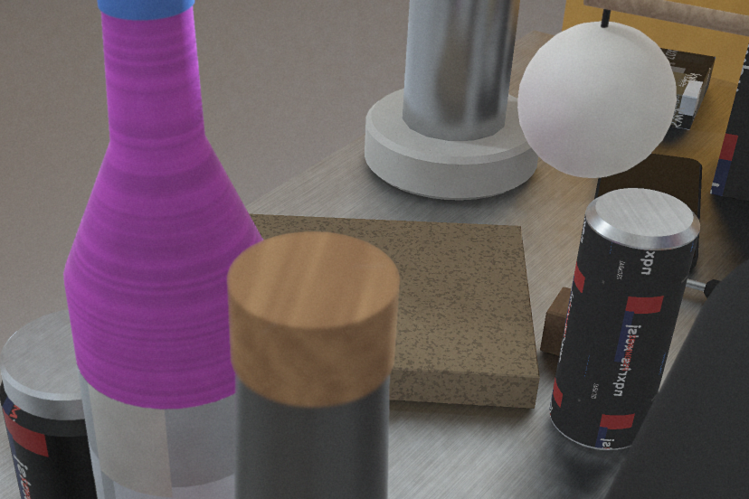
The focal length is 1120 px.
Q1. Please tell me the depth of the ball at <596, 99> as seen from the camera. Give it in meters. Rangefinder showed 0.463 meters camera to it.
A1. 0.463

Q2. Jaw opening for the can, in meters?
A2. 0.061

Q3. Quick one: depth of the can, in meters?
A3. 0.641

